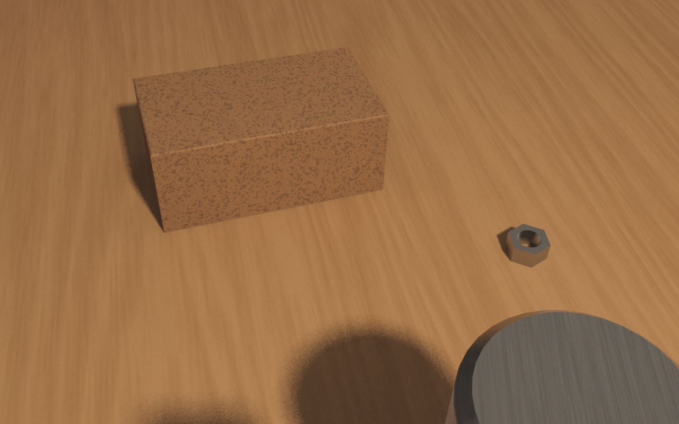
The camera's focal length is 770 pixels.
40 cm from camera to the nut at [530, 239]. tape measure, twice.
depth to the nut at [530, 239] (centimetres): 40
